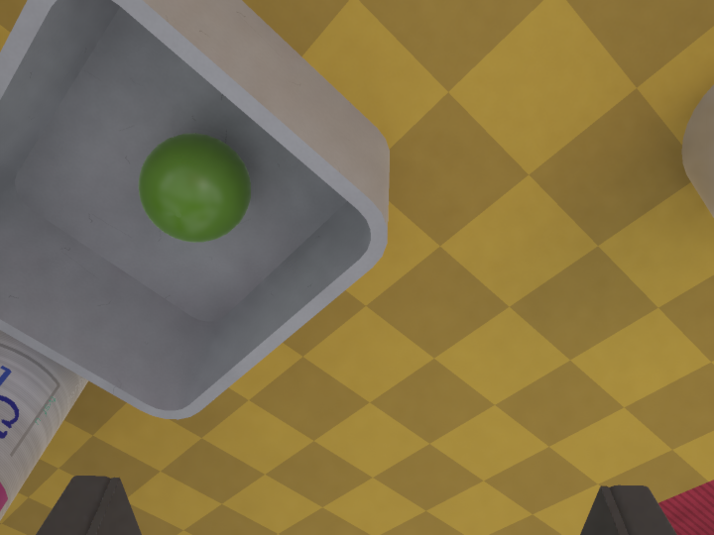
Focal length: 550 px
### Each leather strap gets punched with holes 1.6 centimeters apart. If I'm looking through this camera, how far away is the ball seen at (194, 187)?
It's about 14.3 centimeters away.

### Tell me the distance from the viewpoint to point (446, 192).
About 17.5 centimeters from the camera.

